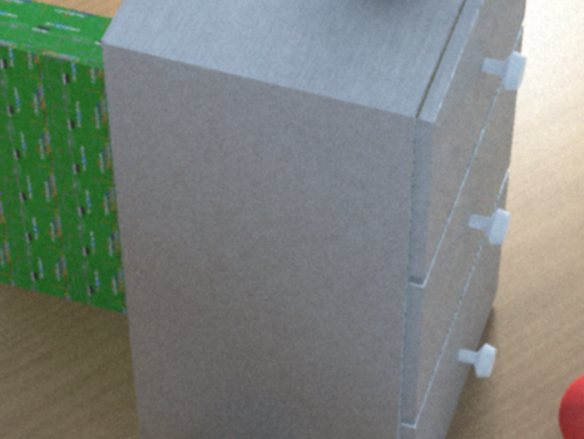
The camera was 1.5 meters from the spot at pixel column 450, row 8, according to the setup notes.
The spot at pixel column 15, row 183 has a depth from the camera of 1.89 meters.
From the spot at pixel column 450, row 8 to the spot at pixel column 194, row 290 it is 0.3 meters.
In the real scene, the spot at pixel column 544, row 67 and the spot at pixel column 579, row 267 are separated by 0.25 meters, point to point.
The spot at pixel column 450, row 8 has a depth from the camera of 1.5 meters.
